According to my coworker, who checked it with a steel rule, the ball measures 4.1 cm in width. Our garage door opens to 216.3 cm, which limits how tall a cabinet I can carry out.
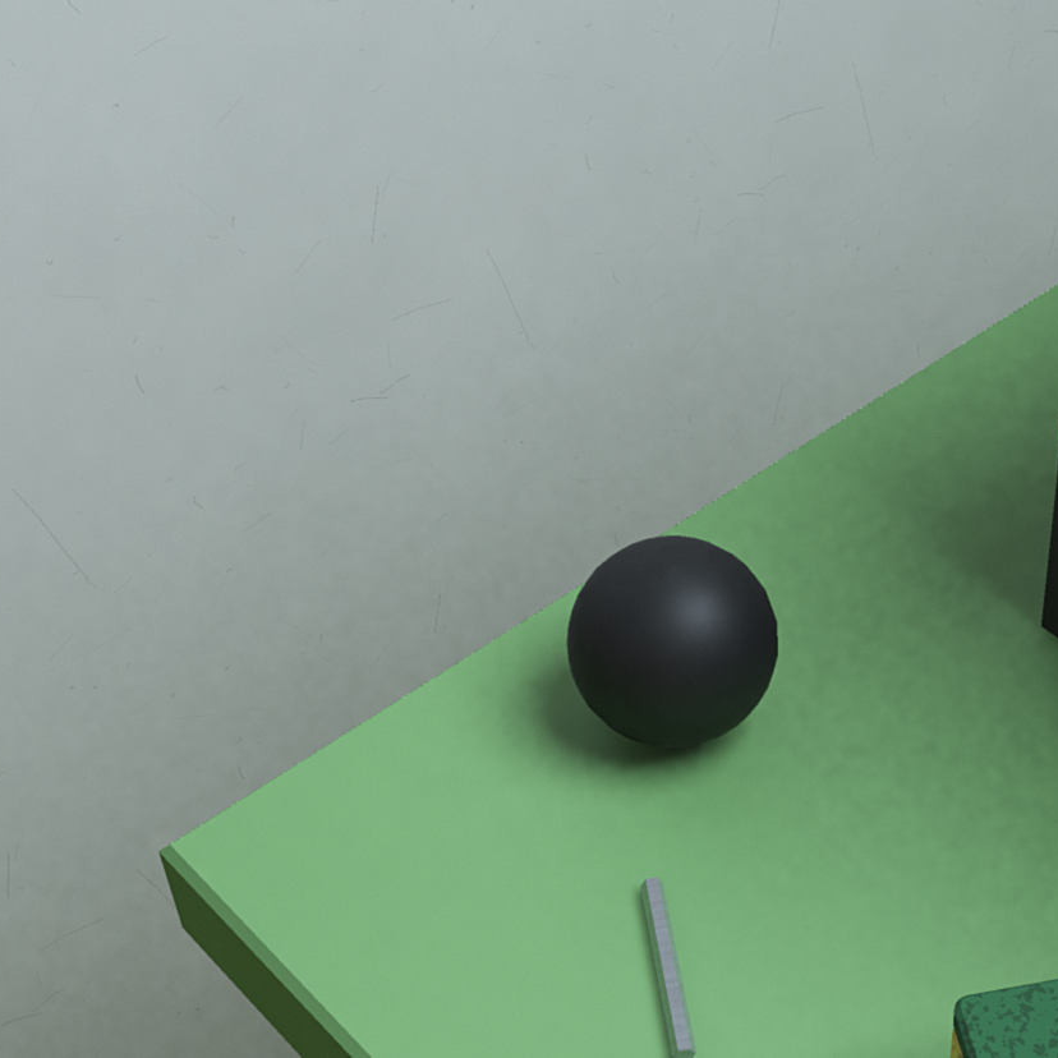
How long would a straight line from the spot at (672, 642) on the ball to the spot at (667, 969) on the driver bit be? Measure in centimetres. 6.1 cm
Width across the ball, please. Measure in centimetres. 4.1 cm
